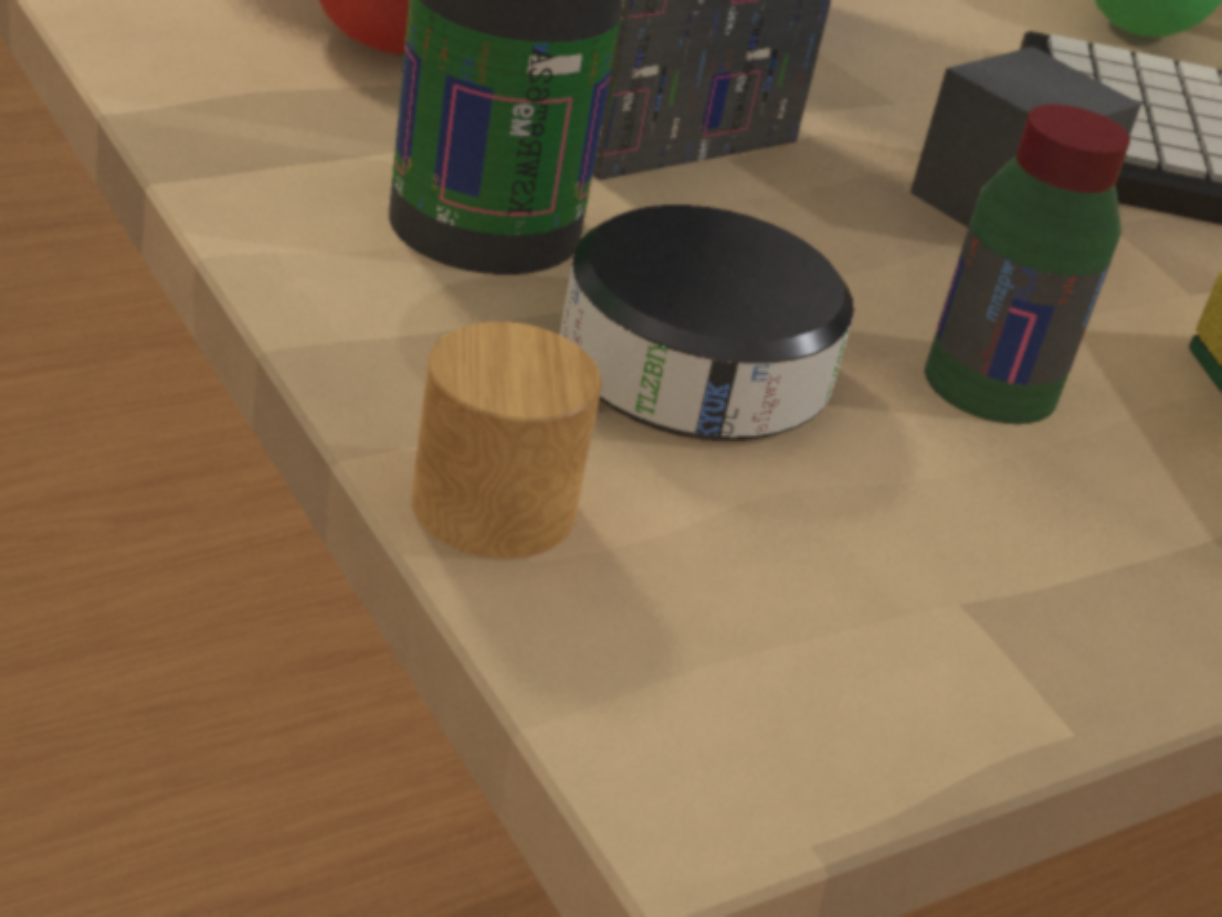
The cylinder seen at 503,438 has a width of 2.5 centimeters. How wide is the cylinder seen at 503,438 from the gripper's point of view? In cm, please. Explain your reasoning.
True span = 2.5 cm (from the question)
There's nothing to calculate: the width is 2.5 cm.
